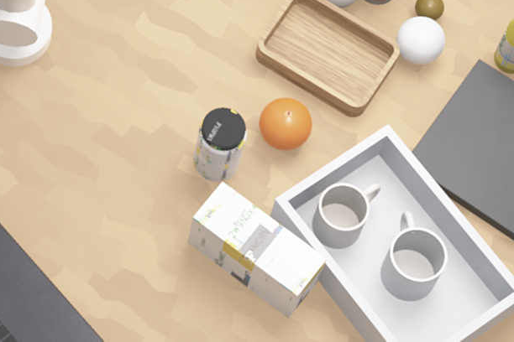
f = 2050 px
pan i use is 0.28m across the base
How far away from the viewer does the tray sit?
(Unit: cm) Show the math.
True span ≈ 18.6 cm
Edges: (273, 19), (381, 84)
Span in pixels = sqrt((381 - 273)^2 + (84 - 19)^2) = 126 px
Depth = focal length * true span / span in pixels = 2050 * 18.6 / 126 = 302.6 cm
